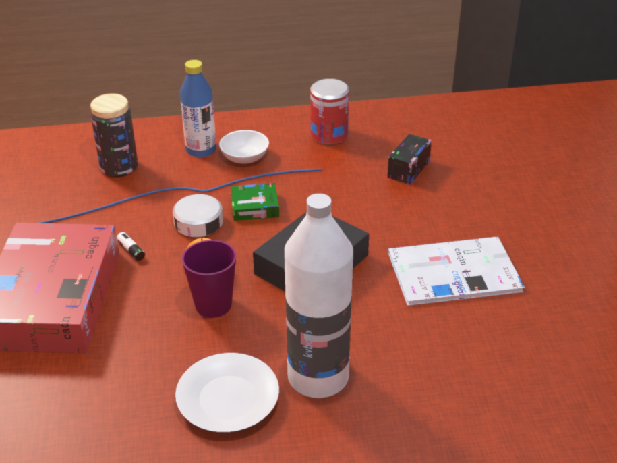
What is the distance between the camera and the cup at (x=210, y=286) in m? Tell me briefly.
Maybe 1.35 metres.
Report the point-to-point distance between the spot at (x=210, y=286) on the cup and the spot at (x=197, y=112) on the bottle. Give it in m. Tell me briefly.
~0.46 metres
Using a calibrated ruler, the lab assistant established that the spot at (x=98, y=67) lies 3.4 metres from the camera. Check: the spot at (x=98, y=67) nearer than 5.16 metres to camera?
Yep.
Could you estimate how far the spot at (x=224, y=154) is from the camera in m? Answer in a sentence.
The depth is 1.71 metres.
